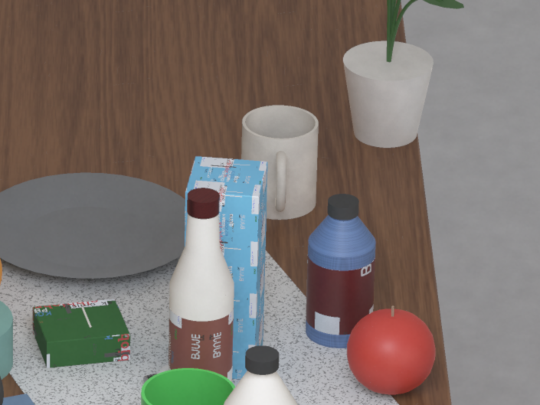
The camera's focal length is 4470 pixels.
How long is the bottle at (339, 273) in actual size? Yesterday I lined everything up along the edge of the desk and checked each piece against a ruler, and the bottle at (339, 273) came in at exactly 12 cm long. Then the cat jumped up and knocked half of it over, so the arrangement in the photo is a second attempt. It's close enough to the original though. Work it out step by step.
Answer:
Physical size ≈ 12.0 cm, as given
Answer: 12.0 cm
